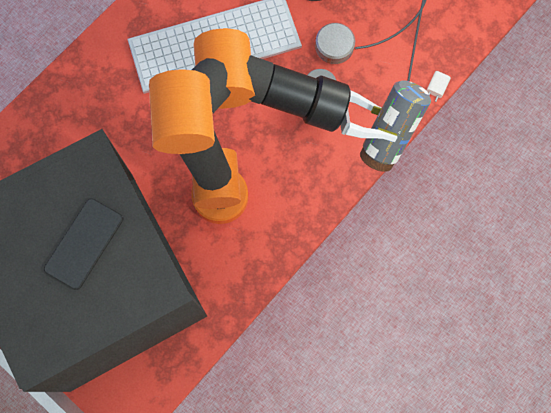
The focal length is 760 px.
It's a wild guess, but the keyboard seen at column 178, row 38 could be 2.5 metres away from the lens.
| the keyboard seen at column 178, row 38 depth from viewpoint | 1.65 metres |
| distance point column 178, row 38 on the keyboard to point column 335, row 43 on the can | 0.34 metres |
